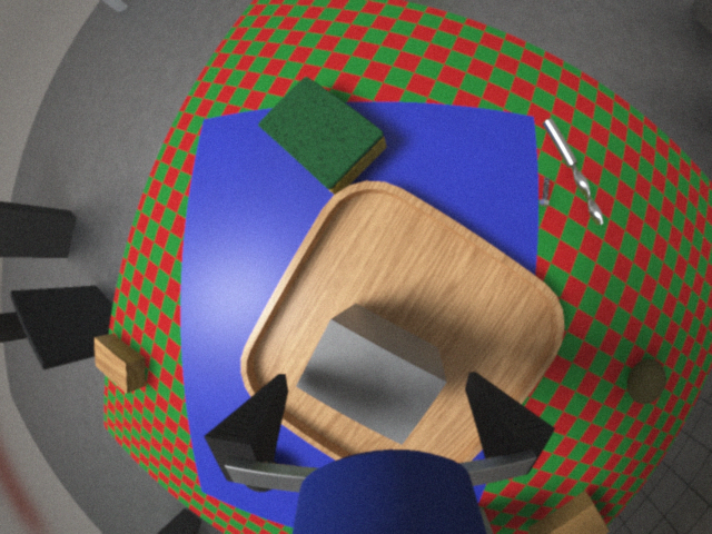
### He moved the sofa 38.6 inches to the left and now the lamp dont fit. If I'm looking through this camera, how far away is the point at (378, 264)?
roughly 9.1 inches

